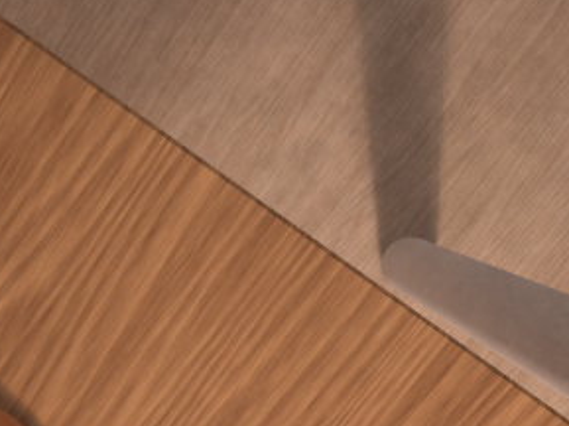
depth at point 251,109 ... 38 inches
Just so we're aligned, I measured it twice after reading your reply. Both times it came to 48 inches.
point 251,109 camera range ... 48 inches
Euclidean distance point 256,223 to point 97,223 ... 3 inches
